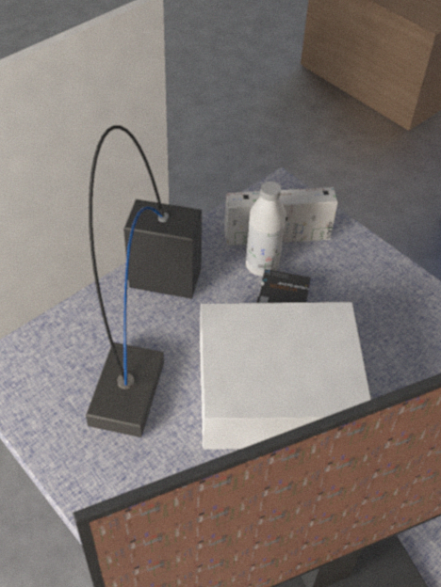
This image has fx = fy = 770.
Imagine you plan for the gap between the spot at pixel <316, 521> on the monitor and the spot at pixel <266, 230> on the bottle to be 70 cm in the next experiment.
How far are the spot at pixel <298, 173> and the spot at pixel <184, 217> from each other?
148.5 cm

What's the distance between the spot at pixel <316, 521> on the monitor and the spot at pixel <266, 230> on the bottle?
56.4 cm

